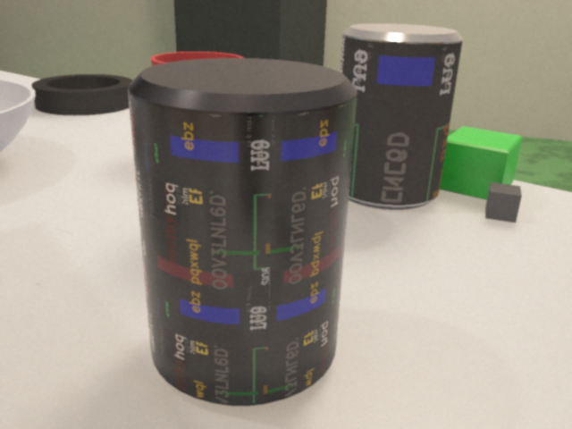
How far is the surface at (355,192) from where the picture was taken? 35.8 centimetres
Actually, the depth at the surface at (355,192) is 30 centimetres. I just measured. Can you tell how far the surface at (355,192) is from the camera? 30 centimetres
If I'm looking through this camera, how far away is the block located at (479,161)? 31 centimetres
